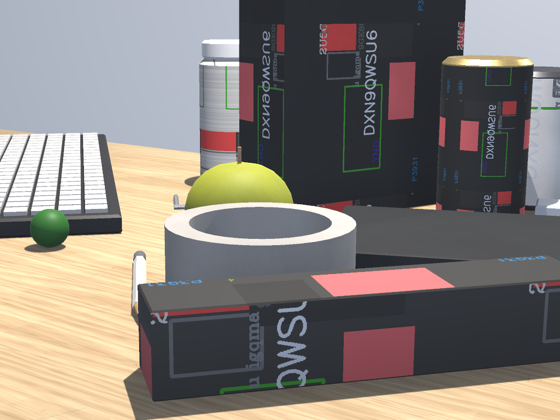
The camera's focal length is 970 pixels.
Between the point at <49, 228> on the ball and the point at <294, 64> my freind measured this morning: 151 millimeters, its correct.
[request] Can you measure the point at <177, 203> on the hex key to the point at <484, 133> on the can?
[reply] I get 179 millimeters.
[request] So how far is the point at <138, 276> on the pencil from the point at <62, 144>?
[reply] It comes to 357 millimeters.
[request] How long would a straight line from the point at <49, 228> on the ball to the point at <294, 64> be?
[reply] I get 151 millimeters.
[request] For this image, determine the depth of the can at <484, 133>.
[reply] That's 502 millimeters.
